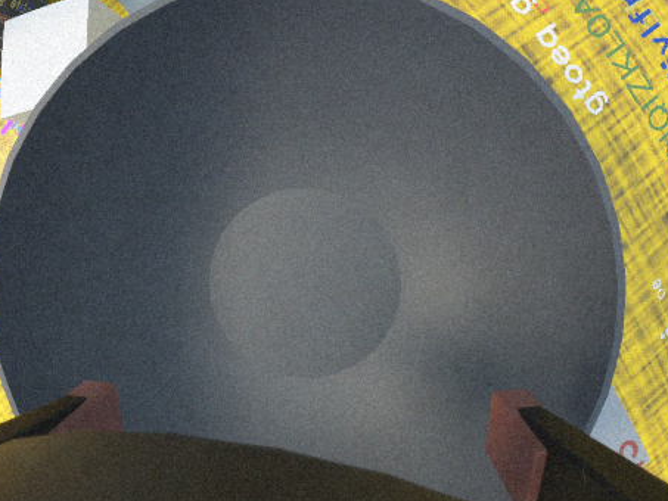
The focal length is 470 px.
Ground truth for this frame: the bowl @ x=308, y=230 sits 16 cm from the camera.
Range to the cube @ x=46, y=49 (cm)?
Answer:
12 cm
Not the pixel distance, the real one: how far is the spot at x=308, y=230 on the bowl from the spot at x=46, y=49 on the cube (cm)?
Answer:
11 cm
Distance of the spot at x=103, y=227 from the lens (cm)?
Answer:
14 cm
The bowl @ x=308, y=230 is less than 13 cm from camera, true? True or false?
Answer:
false
